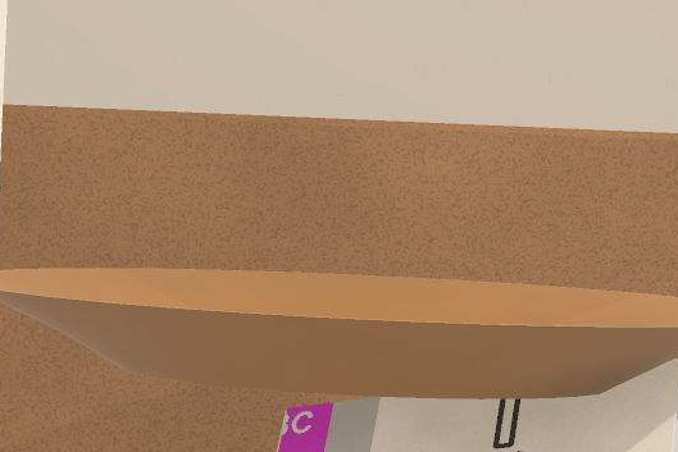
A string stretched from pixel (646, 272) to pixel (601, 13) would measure 3.431 metres.
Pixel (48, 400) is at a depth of 1.061 metres.
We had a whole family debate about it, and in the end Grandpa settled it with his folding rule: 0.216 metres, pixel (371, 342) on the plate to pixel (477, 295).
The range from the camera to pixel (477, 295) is 1.071 metres.
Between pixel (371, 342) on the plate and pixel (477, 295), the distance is 0.216 metres.
